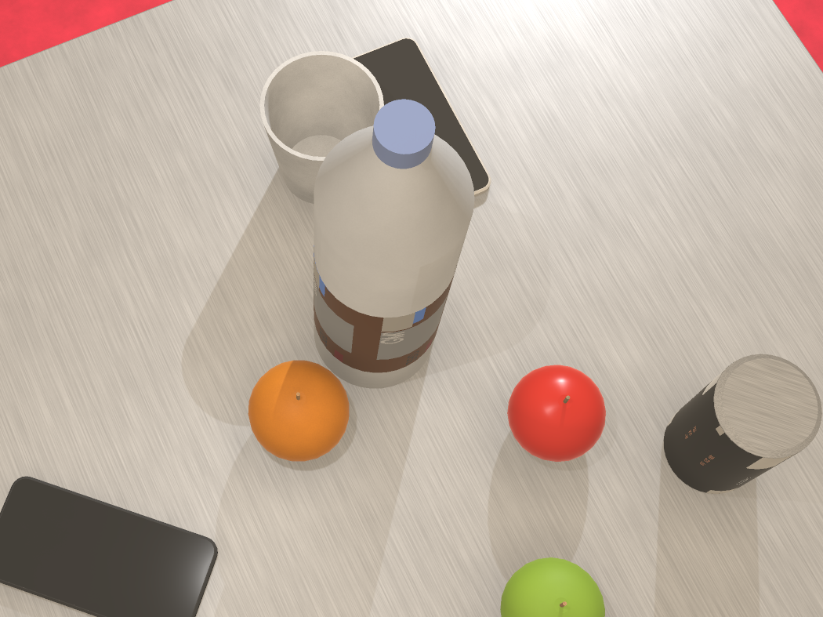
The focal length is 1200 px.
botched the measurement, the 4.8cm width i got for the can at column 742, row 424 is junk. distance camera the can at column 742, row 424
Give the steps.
True size ≈ 6.6 cm
Endpoints: (714, 379), (768, 470)
Size in the image = √((768 - 714)² + (470 - 379)²) = 106 px
Depth = focal length · true size / size in the image = 1200 · 6.6 / 106 = 74.7 cm
